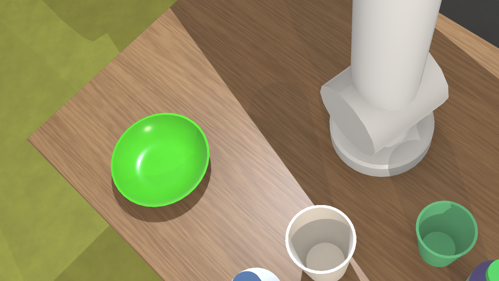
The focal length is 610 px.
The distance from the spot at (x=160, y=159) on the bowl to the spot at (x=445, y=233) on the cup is 39.2 centimeters.
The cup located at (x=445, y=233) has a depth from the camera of 75.1 centimeters.
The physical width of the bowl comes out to 13.8 centimeters.
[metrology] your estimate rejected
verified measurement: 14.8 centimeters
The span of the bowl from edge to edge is 14.8 centimeters.
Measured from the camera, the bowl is 92 centimeters away.
